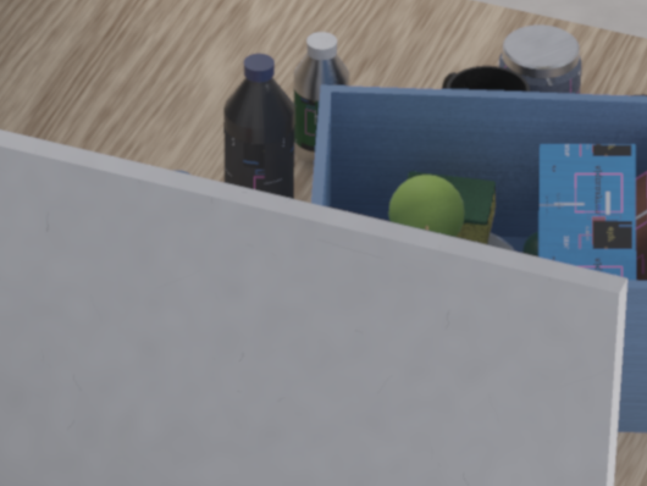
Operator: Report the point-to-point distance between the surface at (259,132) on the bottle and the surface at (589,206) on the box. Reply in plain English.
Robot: Looks like 0.36 metres.
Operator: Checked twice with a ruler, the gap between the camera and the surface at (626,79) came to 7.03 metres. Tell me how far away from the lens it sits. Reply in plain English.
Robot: From what you told me, 7.03 metres.
